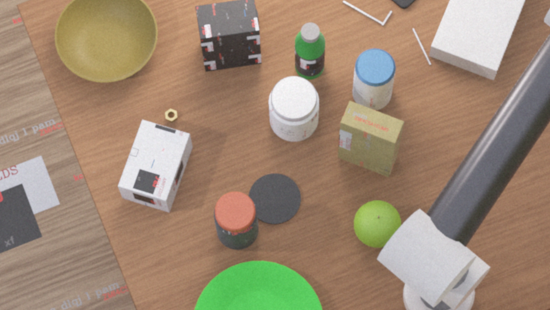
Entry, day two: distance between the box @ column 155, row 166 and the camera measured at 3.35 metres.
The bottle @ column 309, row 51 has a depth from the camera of 3.36 metres.
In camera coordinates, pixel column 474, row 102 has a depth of 3.49 metres.
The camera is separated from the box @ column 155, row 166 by 3.35 metres.
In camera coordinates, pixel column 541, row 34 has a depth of 3.54 metres.
